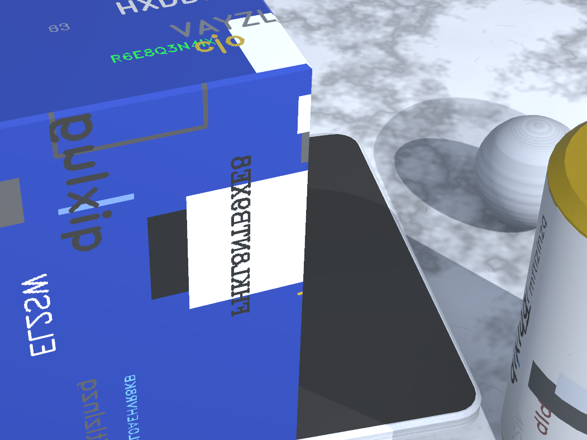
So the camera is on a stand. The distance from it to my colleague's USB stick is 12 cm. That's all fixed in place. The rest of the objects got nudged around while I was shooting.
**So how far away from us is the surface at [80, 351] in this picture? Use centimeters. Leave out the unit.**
25

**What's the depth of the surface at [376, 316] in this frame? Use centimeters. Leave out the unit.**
47

